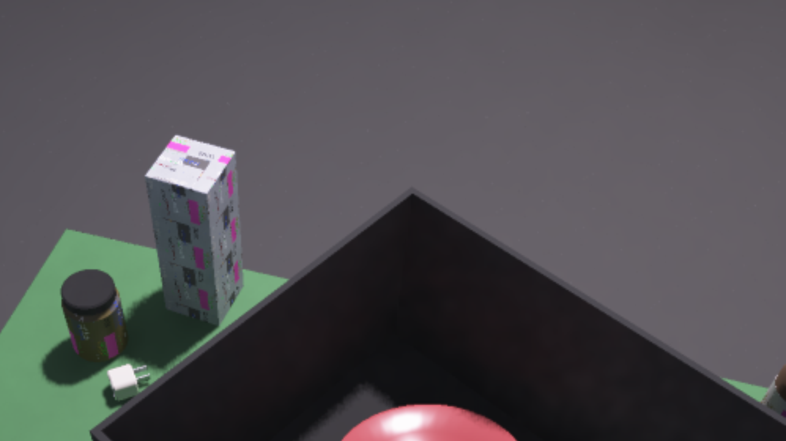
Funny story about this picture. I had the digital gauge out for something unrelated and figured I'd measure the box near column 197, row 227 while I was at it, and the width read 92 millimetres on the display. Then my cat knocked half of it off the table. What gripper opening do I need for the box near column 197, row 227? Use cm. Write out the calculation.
True span = 9.2 cm (from the question)
Answer: 9.2 cm
